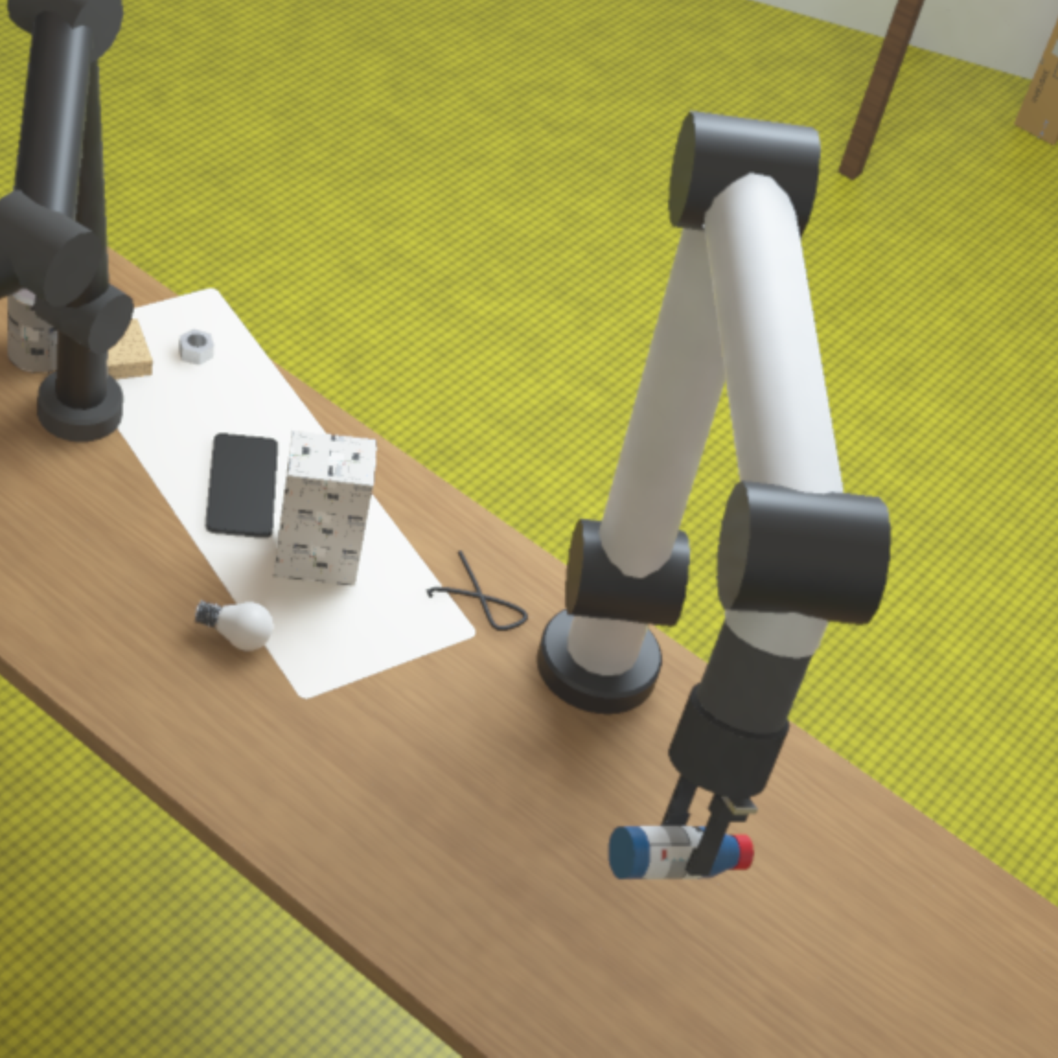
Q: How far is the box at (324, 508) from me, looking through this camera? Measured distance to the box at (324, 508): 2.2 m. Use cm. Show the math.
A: Depth = 220.0 cm (as stated)
There's nothing to calculate: the depth is 220.0 cm.
